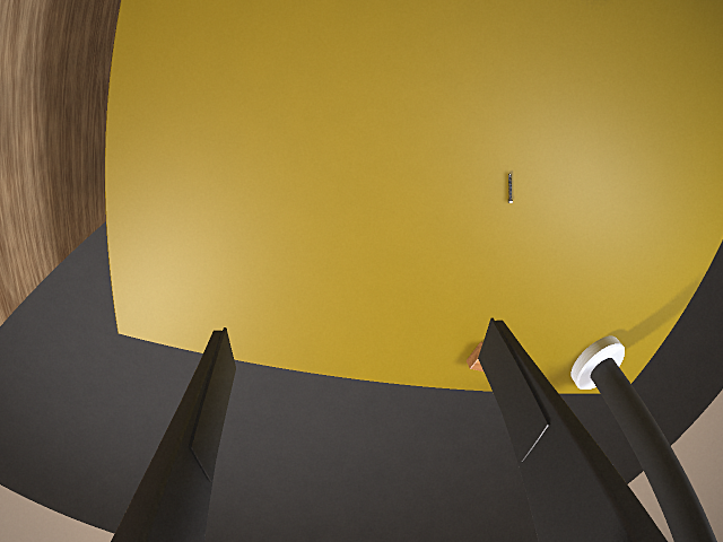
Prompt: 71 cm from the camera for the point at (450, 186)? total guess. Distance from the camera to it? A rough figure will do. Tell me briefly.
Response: The depth is 29 cm.

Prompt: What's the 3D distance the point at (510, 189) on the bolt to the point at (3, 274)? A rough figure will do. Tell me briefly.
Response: My estimate is 55 cm.

